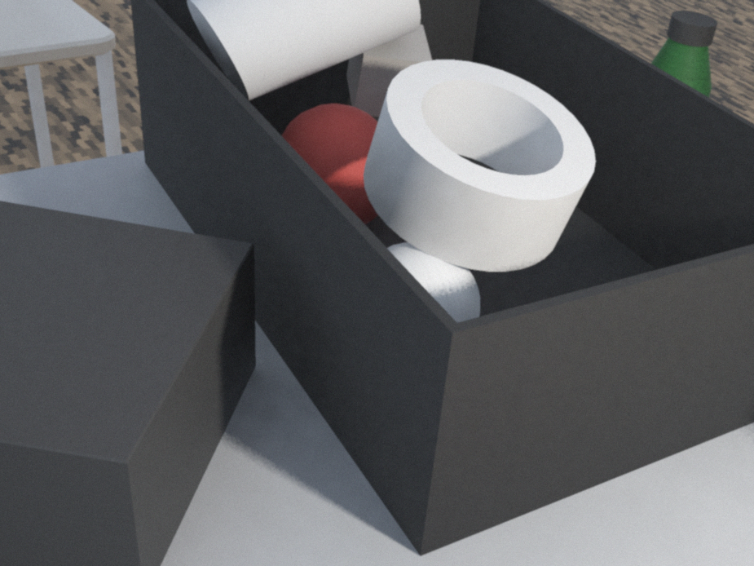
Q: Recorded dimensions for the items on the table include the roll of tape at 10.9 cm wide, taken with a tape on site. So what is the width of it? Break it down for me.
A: True size ≈ 10.9 cm, as given
Answer: 10.9 cm
